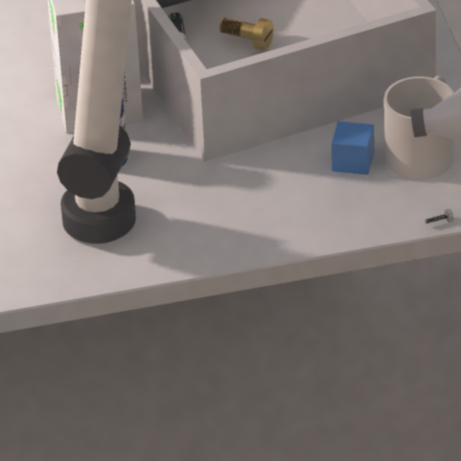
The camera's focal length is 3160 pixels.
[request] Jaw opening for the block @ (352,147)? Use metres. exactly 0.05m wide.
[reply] 0.05
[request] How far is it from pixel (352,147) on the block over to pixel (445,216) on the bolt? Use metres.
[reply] 0.14
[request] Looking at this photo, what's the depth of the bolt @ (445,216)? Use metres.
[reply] 3.62
